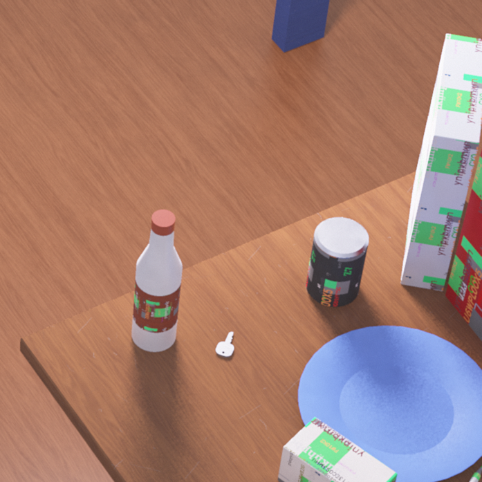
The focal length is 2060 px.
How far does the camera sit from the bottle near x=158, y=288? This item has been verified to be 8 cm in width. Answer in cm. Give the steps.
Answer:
Physical span ≈ 8.0 cm (given)
Opposite edges: (136, 278), (180, 282)
Span in the image = √((180 − 136)² + (282 − 278)²) = 44 px
Distance from the camera = focal length × physical span / span in the image = 2060 × 8.0 / 44 = 374.5 cm
